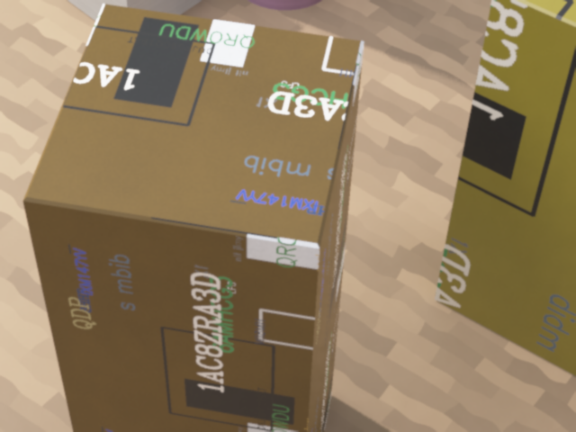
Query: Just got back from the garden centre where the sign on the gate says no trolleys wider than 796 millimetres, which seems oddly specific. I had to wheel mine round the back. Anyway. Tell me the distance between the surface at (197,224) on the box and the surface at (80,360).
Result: Around 80 millimetres.
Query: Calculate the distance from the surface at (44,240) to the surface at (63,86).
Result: Around 286 millimetres.
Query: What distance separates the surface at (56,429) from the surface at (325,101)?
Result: Around 211 millimetres.
